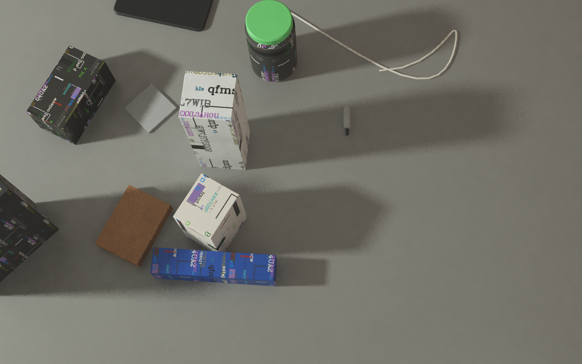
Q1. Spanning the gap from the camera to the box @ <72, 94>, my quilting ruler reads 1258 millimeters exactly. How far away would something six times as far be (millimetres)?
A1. That would be 7548 millimeters.

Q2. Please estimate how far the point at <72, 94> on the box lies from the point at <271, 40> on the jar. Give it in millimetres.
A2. From the point at <72, 94> on the box to the point at <271, 40> on the jar it is 328 millimeters.

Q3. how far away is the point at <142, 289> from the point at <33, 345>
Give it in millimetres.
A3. The 3D distance between the point at <33, 345> and the point at <142, 289> comes to 180 millimeters.

